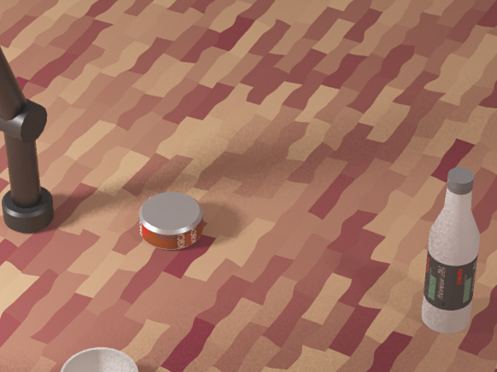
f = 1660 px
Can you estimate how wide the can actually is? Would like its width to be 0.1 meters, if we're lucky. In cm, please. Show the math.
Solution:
Depth ≈ 217.8 cm
Edge pixels: (139, 220), (202, 220)
Apparent size = 202 − 139 = 63 px
Physical size = depth × apparent size / focal length = 217.8 × 63 / 1660 = 8.3 cm
